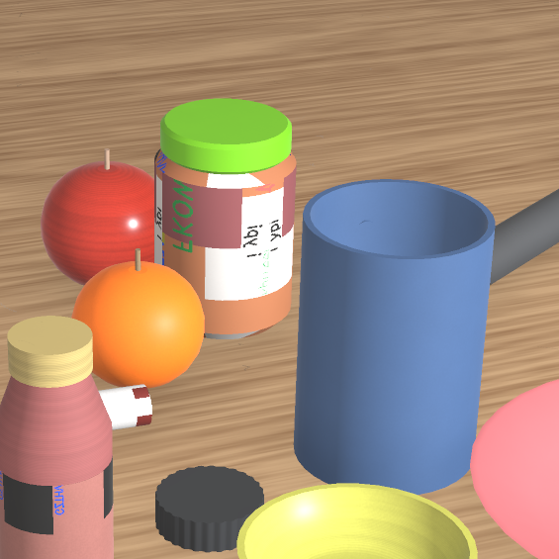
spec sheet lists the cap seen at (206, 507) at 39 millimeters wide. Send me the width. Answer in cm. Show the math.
Physical size ~ 3.9 cm (given)
No estimate is needed, so the answer is 3.9 cm.
